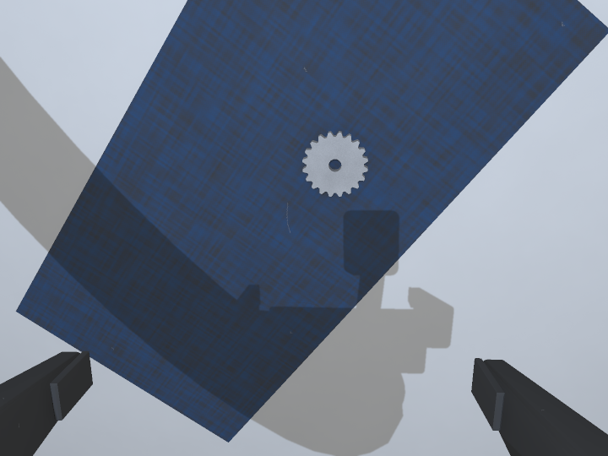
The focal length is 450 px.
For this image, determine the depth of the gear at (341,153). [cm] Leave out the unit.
37.8
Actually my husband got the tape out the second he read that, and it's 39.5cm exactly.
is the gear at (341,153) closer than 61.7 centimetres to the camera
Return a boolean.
True
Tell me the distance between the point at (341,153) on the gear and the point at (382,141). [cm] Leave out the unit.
3.7
